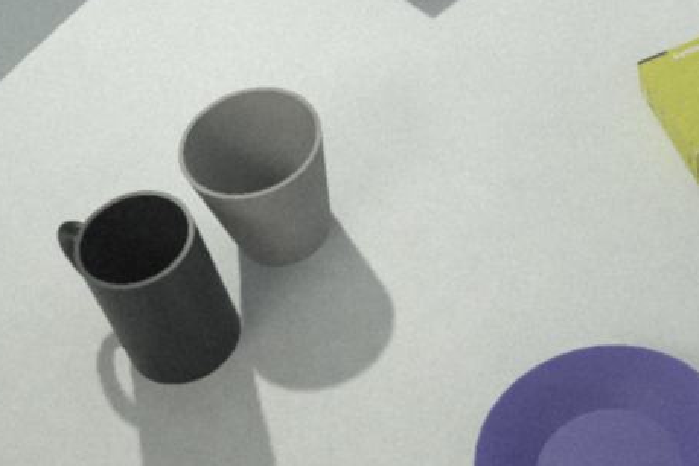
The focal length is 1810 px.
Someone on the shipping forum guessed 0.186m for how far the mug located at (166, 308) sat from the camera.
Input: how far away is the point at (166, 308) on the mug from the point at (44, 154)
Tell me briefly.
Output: Roughly 0.238m in a straight line.
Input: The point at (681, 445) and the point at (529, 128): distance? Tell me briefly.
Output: 0.257m
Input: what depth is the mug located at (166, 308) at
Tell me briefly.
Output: 1.018m, roughly.
